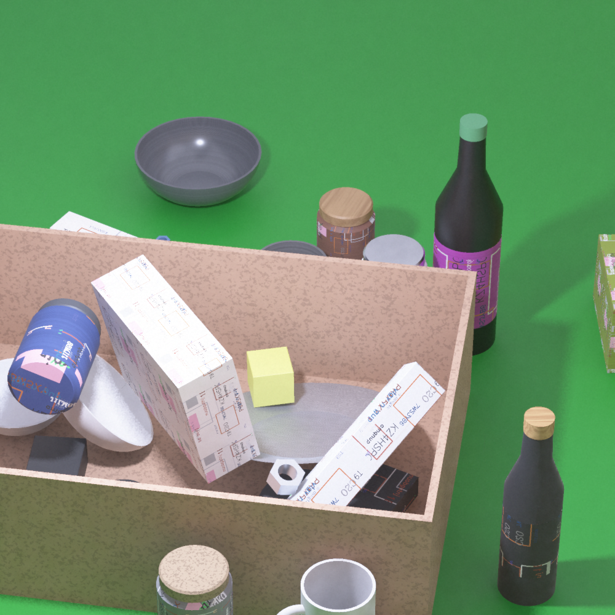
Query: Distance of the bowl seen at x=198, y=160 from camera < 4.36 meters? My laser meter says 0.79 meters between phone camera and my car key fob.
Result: Yep.
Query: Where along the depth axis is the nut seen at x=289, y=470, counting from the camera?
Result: 2.52 meters.
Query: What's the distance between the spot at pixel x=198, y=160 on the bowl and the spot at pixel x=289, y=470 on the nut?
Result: roughly 0.72 meters
